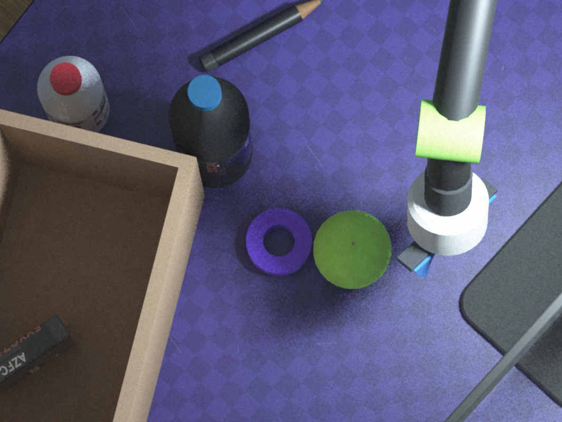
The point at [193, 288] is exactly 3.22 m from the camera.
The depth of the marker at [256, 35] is 3.24 m.
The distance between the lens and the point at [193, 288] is 3.22 m.
